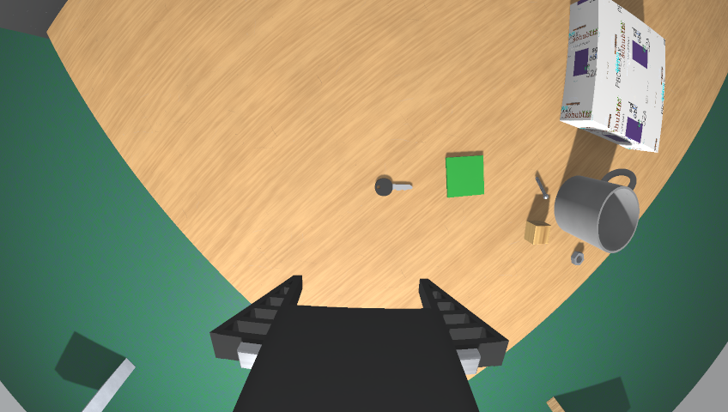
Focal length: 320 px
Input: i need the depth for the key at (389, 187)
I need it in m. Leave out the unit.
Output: 0.38
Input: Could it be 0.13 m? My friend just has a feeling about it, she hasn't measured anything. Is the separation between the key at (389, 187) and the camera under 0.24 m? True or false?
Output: False
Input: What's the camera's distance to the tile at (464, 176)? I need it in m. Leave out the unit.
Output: 0.38
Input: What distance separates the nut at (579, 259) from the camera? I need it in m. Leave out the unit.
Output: 0.42
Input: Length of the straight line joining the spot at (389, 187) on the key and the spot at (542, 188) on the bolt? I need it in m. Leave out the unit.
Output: 0.21
